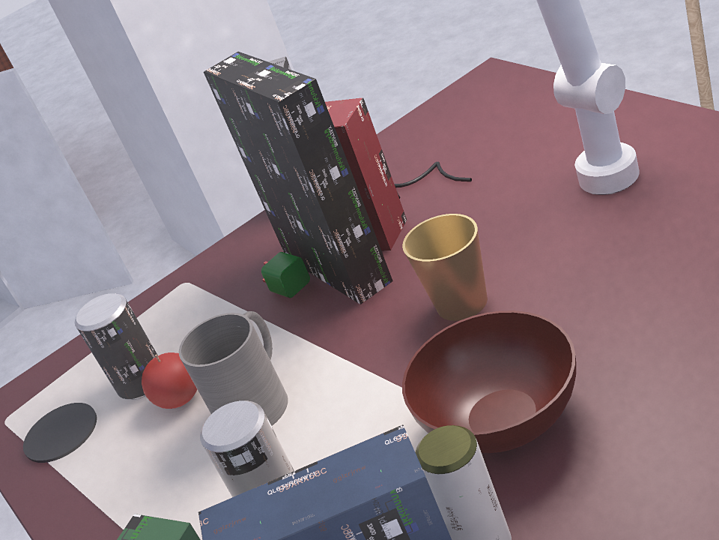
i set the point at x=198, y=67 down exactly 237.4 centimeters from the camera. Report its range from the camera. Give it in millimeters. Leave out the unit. 2374
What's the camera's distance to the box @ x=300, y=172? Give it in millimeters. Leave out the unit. 1233
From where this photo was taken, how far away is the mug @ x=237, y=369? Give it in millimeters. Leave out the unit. 1145
